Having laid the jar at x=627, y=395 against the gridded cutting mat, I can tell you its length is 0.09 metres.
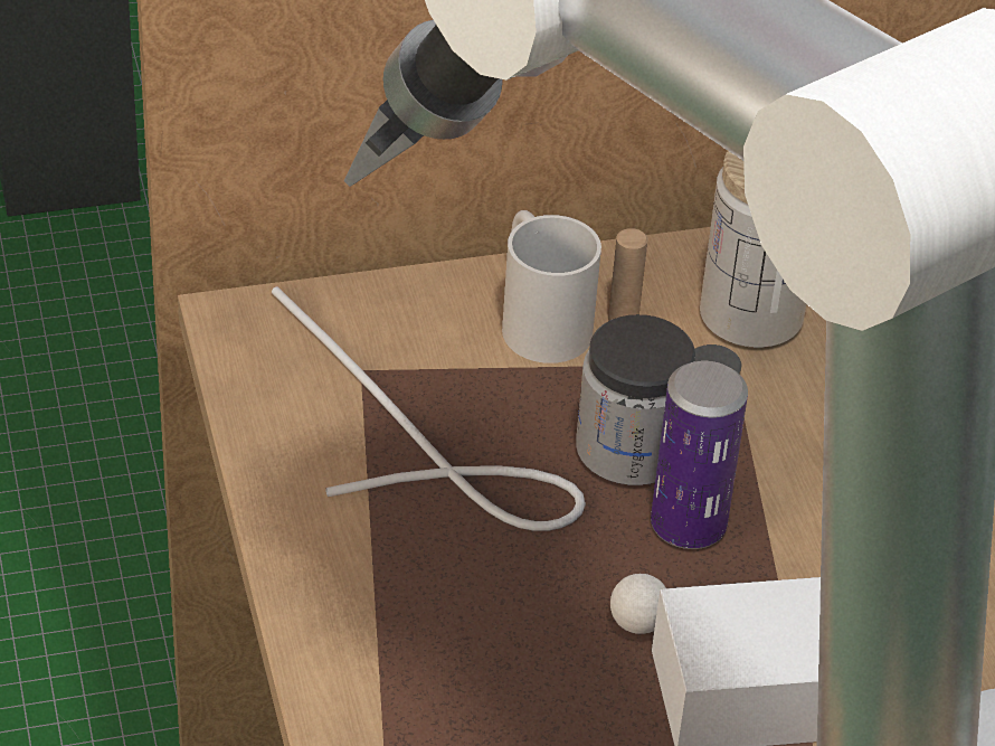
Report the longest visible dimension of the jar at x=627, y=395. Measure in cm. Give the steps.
Physical size = 9.0 cm, as given
No estimate is needed, so the answer is 9.0 cm.
